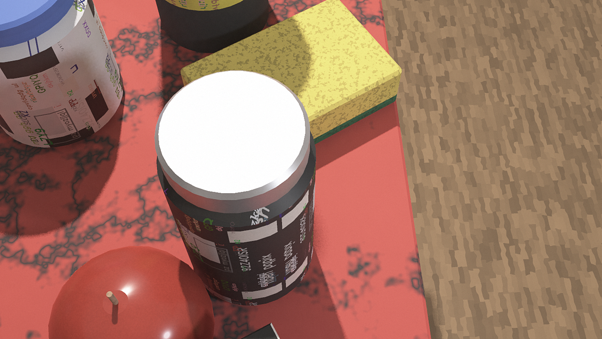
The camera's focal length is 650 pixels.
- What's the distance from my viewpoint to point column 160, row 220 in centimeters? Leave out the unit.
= 37.2
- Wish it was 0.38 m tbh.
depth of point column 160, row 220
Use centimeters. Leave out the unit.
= 37.2
